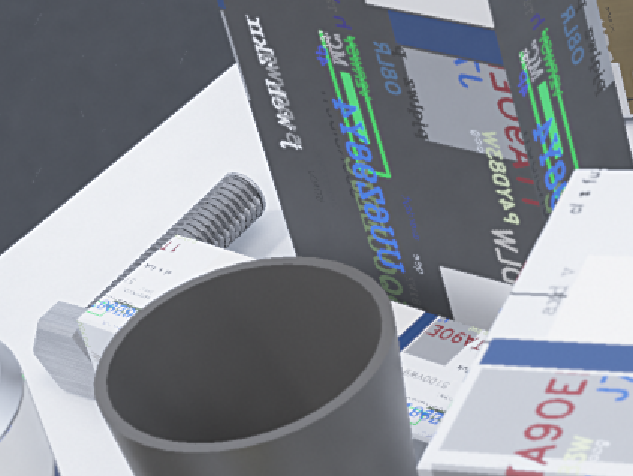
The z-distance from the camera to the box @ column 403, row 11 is 29.4 in.
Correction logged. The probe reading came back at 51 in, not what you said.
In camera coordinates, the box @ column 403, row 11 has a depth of 51 in.
